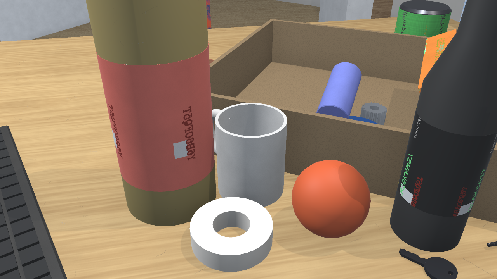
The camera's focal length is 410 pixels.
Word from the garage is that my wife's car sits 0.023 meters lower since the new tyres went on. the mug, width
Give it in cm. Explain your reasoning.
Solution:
Depth ≈ 38.4 cm
Edges: (216, 154), (285, 154)
Size in the image = 285 - 216 = 69 px
Actual size = depth × size in the image / focal length = 38.4 × 69 / 410 = 6.5 cm
